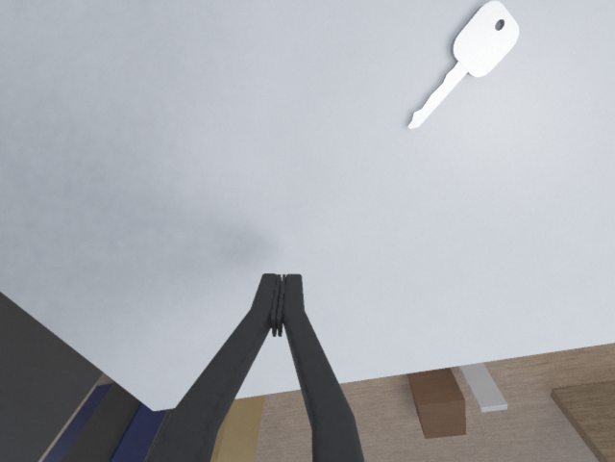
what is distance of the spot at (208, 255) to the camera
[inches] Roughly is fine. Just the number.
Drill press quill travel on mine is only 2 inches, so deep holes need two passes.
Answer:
7
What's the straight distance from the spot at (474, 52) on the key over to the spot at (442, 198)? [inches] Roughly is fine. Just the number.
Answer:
3
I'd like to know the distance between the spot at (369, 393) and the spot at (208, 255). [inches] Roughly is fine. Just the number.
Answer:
83
